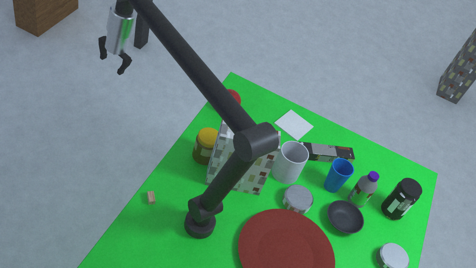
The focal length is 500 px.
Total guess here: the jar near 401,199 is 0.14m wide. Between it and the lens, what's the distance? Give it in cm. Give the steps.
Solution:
Physical size: about 6.7 cm
Edge pixels: (392, 190), (410, 206)
Size in the image = sqrt((410 - 392)^2 + (206 - 190)^2) = 24 px
Depth = focal length * physical size / size in the image = 500 * 6.7 / 24 = 139.6 cm
